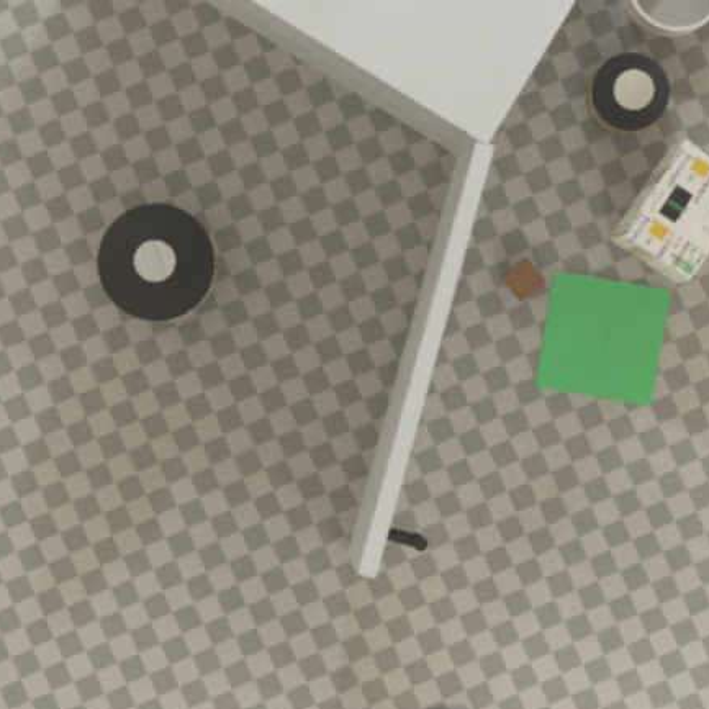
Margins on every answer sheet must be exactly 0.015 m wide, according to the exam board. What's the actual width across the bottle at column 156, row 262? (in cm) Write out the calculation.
Distance ≈ 483.9 cm
Edges: (97, 262), (215, 262)
Span in the image = 215 - 97 = 118 px
Focal length ≈ 6500 px
Actual span = distance · span in the image / focal length = 483.9 · 118 / 6500 = 8.8 cm
